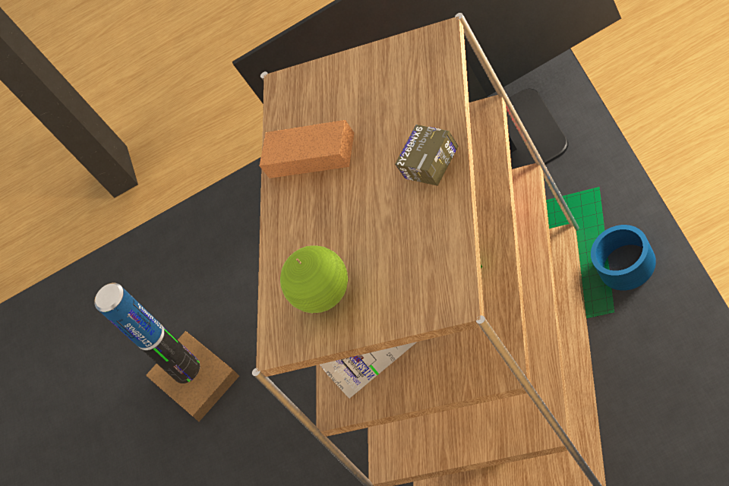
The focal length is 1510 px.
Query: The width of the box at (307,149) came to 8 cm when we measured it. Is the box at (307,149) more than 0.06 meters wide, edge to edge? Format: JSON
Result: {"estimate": true}
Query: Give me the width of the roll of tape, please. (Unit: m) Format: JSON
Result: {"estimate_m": 0.12}
